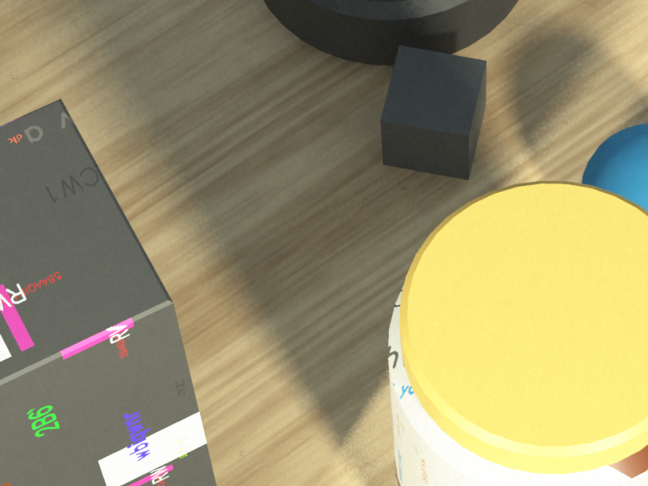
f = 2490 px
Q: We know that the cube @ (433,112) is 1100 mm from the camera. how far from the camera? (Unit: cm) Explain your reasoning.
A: Depth ≈ 110.0 cm (your figure)
So the depth is 110.0 cm.
